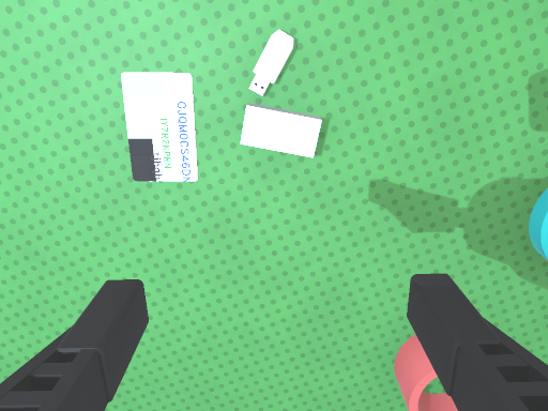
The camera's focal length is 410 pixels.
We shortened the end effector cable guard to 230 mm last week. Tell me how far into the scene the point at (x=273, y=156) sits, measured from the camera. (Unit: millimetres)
331

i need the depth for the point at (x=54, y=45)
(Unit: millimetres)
303

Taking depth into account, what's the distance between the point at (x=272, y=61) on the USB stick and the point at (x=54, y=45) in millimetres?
163

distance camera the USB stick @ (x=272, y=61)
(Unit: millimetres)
297

